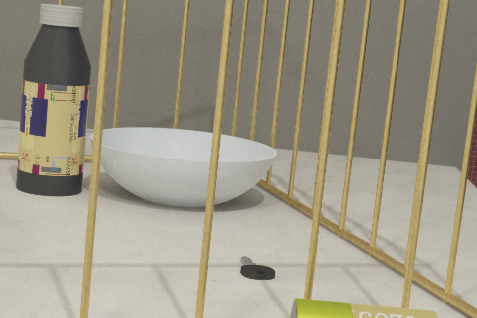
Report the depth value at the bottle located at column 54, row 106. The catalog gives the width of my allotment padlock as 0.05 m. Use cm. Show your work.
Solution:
Real span ≈ 4.6 cm
Endpoints: (22, 98), (88, 103)
Span in pixels = sqrt((88 - 22)^2 + (103 - 98)^2) = 66 px
Focal length ≈ 1030 px
Depth = focal length * real span / span in pixels = 1030 * 4.6 / 66 = 71.8 cm
